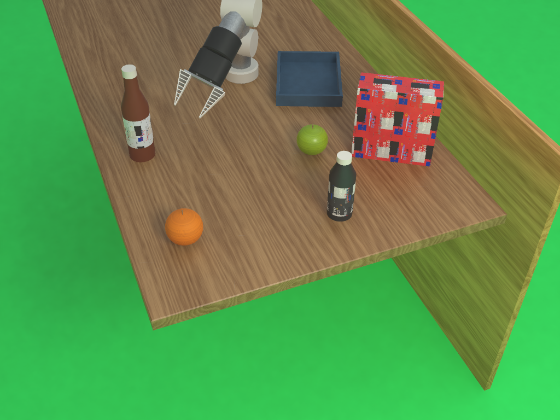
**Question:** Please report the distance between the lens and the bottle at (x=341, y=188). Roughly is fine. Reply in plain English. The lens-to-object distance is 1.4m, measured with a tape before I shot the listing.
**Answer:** It's 1.4m away.

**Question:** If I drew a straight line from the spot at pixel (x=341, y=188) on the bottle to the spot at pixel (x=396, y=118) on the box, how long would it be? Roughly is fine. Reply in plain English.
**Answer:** It comes to 0.2m.

